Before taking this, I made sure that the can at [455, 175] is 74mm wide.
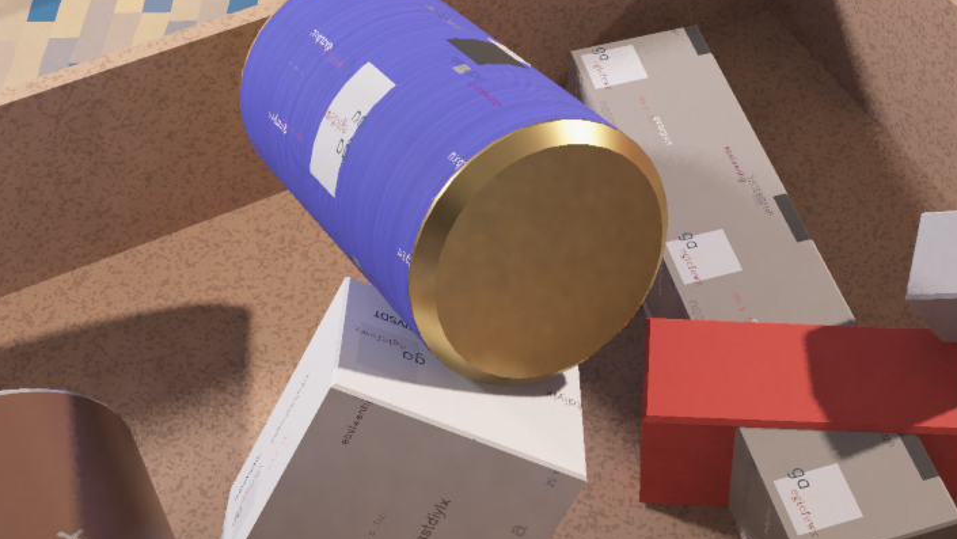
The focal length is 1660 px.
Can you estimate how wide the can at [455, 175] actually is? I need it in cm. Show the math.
Actual size = 7.4 cm, as given
No estimate is needed, so the answer is 7.4 cm.
